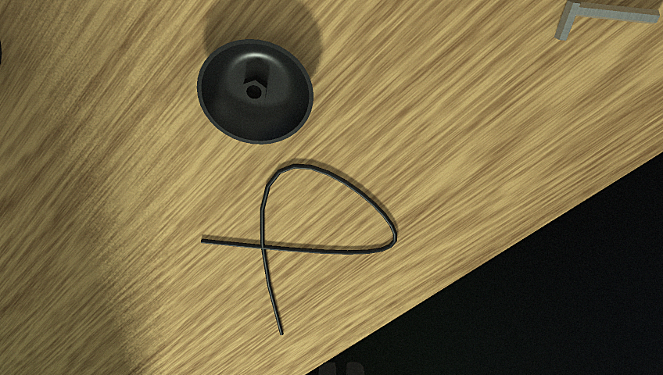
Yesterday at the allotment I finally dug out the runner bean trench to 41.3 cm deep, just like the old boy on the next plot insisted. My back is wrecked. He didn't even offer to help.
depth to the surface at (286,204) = 43.5 cm.
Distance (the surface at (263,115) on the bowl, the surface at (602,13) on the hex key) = 23.6 cm.
